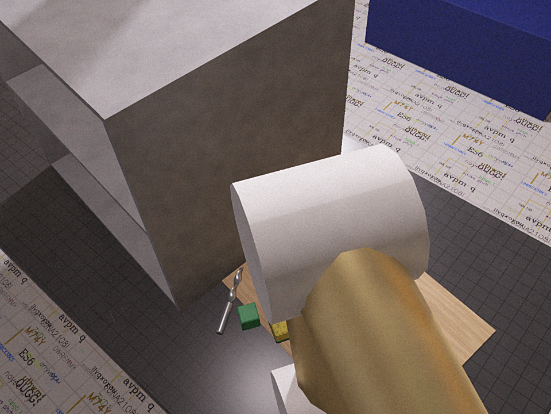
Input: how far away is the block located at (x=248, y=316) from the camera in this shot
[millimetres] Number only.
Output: 705
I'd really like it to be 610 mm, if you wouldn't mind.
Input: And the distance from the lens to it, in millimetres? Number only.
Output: 705
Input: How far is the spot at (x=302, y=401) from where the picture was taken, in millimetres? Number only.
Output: 427
